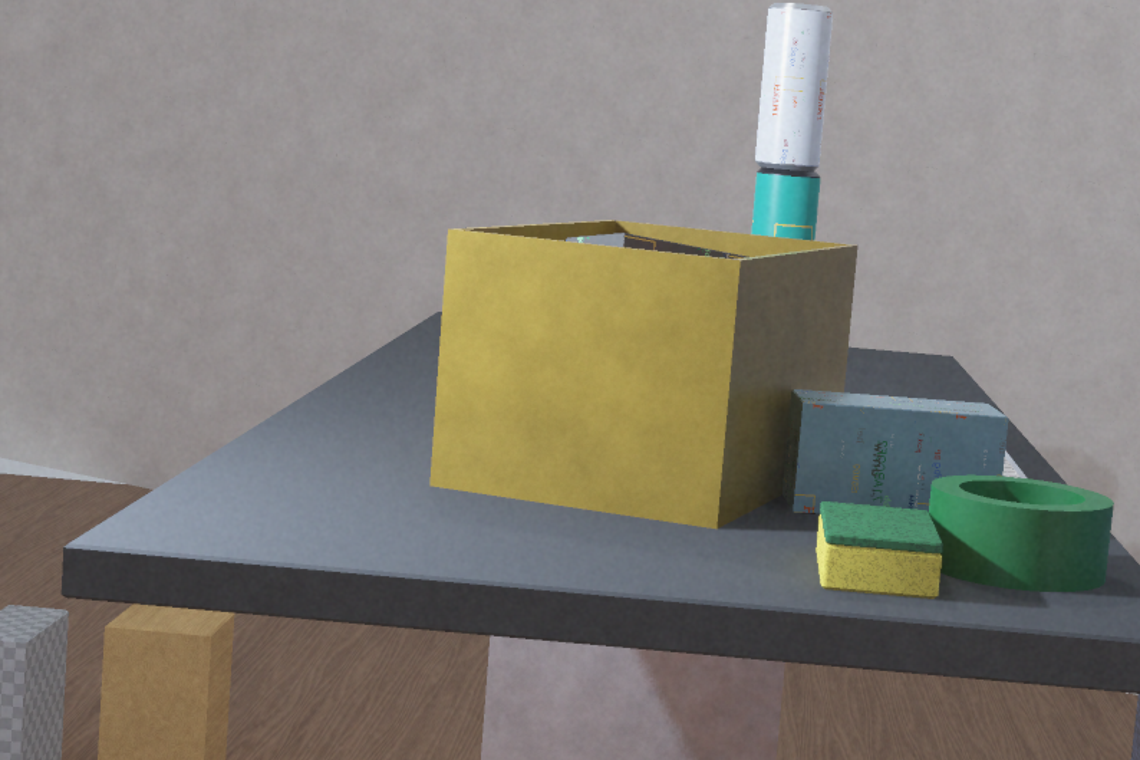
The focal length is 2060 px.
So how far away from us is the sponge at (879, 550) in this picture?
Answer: 1151 mm
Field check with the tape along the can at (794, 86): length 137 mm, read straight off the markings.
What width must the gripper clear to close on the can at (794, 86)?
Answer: 52 mm
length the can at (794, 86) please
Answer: 137 mm
